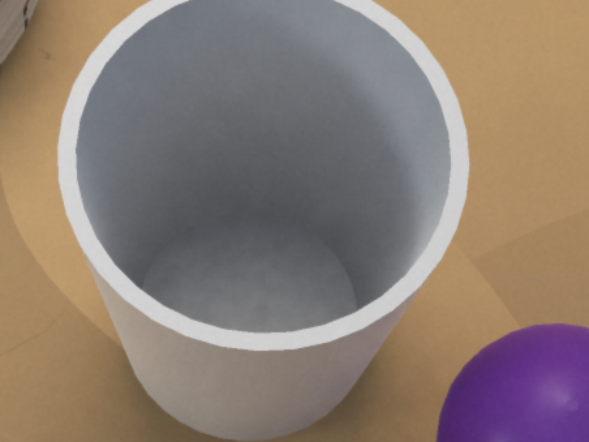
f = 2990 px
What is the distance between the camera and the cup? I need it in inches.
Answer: 22.3
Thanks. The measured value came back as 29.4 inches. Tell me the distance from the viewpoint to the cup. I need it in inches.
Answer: 29.4
